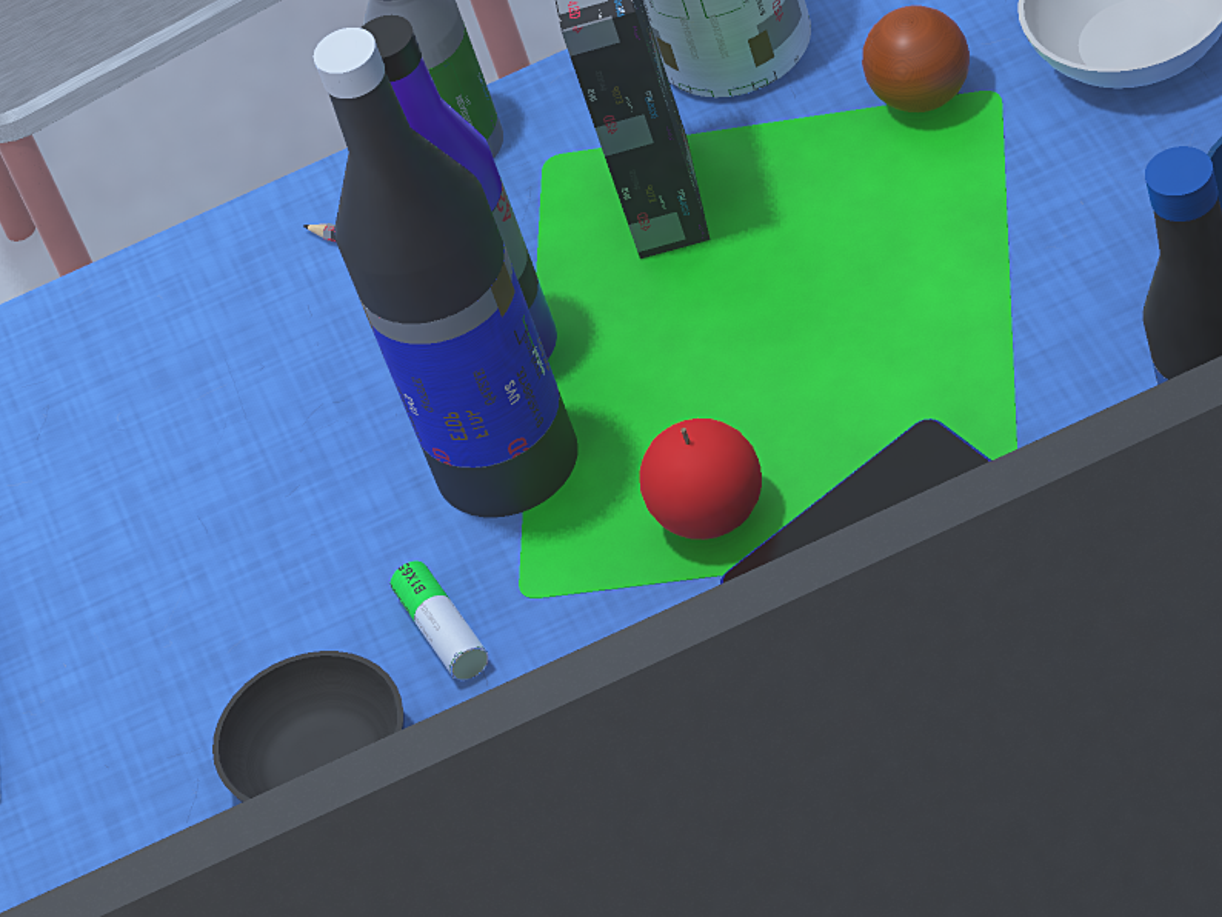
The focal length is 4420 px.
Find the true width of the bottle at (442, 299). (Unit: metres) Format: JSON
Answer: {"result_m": 0.07}
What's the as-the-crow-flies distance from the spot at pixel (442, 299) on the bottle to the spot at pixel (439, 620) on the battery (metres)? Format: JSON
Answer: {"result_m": 0.17}
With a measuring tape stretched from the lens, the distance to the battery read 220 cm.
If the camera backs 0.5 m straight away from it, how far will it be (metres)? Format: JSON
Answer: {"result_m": 2.7}
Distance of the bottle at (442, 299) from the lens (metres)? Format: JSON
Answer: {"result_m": 2.15}
